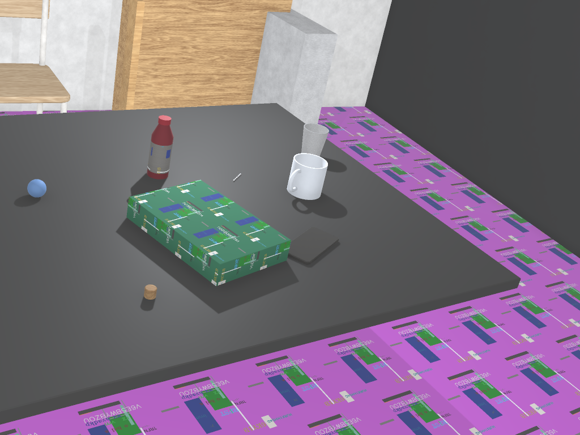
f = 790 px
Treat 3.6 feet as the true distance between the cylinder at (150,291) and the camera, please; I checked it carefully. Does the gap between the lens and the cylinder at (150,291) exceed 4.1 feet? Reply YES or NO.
NO

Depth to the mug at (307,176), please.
Approx. 4.8 feet

